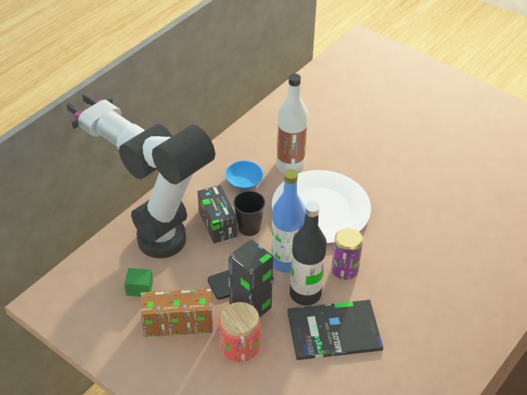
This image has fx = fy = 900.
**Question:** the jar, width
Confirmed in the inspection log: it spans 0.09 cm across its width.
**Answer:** Roughly 0.09m. The 0.09 cm figure must have the wrong number or unit.

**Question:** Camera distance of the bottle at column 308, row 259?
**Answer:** 1.97m.

